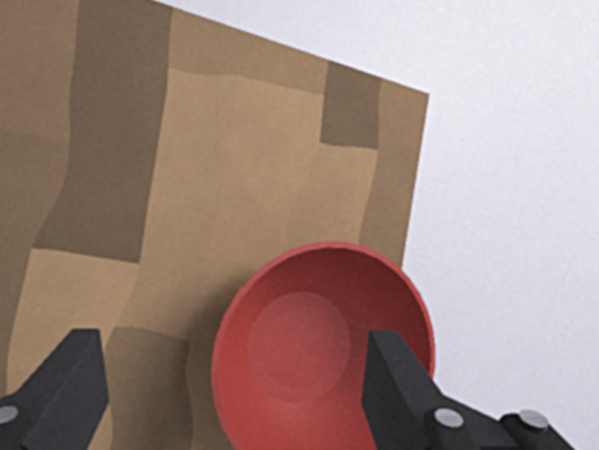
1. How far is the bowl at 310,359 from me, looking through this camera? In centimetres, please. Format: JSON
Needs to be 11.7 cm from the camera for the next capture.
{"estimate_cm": 25.3}
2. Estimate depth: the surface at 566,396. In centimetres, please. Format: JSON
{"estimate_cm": 33.6}
